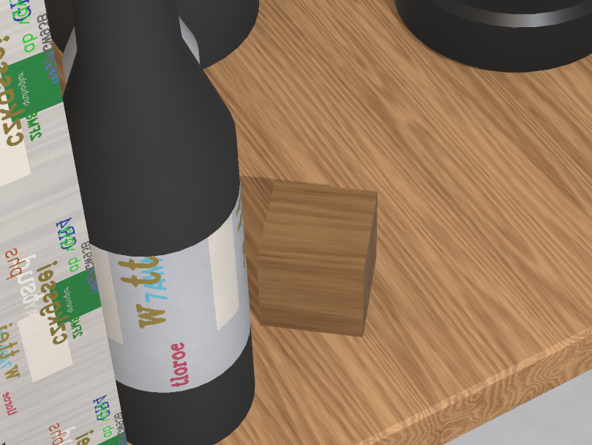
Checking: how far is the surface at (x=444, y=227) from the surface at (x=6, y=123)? 29.8cm
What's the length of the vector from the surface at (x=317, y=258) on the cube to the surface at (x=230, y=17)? 16.4cm
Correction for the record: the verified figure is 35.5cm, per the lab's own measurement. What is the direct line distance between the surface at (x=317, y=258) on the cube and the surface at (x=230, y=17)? 35.5cm
